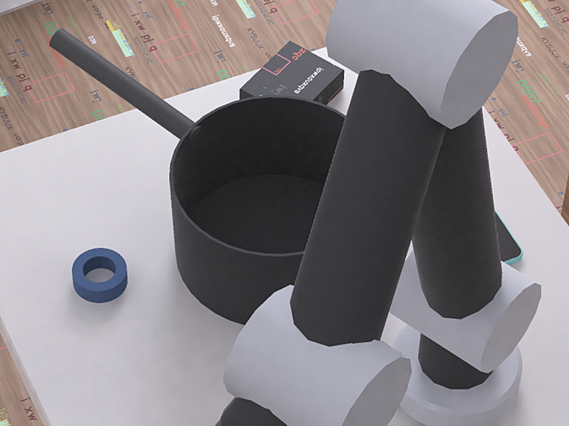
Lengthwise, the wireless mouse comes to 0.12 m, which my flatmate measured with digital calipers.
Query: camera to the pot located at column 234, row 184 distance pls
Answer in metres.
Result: 2.07
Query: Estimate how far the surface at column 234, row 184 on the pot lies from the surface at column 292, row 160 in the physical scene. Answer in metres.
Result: 0.06
